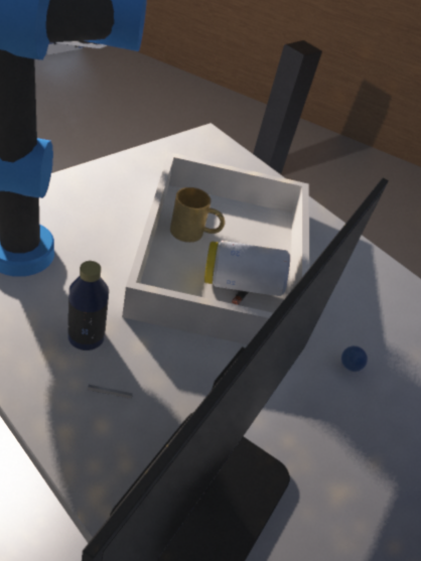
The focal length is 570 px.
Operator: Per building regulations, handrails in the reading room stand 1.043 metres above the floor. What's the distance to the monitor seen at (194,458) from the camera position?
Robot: About 0.456 metres.
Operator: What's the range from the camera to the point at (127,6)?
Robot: About 0.815 metres.
